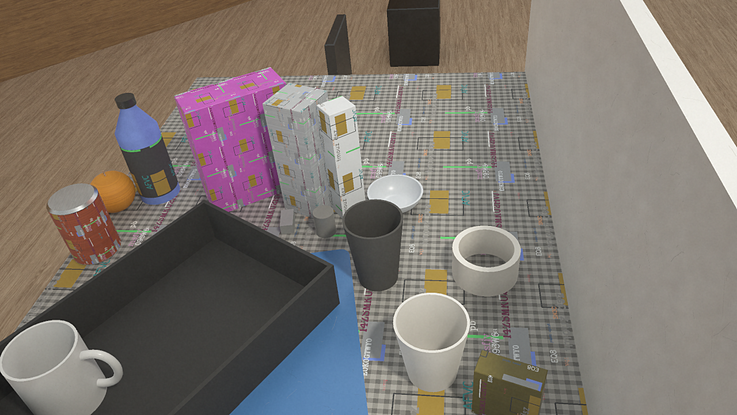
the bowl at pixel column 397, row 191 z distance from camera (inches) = 39.3
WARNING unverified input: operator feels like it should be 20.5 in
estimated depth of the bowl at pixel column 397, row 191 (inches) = 39.3
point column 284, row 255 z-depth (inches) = 32.7
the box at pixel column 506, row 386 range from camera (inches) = 24.4
